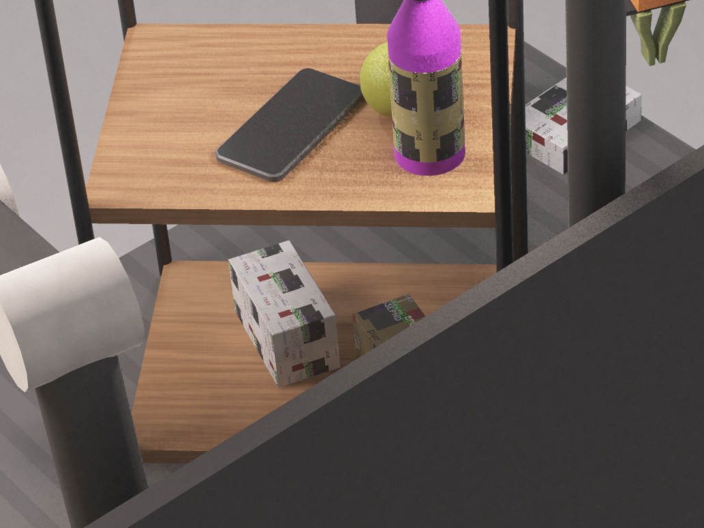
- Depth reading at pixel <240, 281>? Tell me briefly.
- I'd estimate 2.37 m.
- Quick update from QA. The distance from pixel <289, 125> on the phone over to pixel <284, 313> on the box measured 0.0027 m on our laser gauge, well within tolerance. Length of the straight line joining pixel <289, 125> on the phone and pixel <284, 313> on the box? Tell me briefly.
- That 0.0027 m doesn't fit this picture. I'd estimate 0.24 m.
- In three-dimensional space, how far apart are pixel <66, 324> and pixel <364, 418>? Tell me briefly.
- 0.22 m
